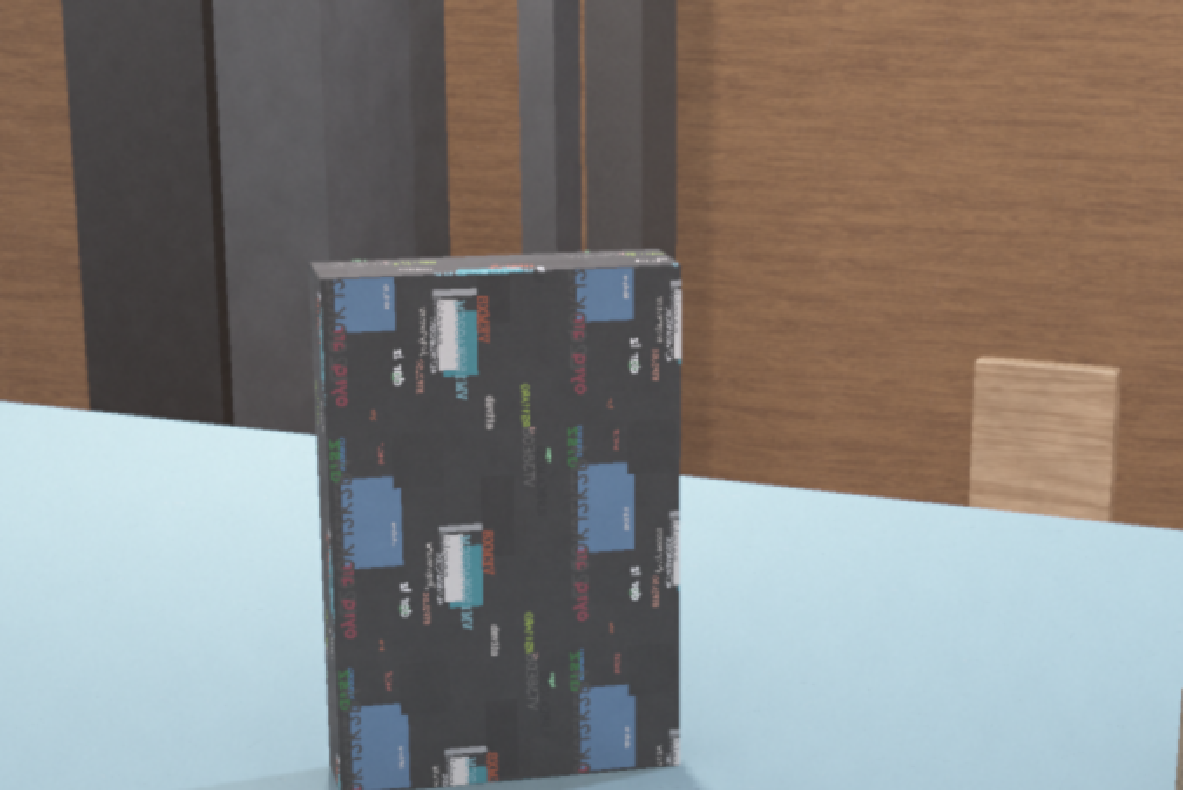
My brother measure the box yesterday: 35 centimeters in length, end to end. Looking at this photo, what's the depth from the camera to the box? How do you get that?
Actual size = 35.0 cm (given)
Opposite edges: (494, 256), (515, 779)
Apparent size = √((515 - 494)² + (779 - 256)²) = 523 px
Focal length ≈ 2590 px
Depth = focal length · actual size / apparent size = 2590 · 35.0 / 523 = 173.3 cm
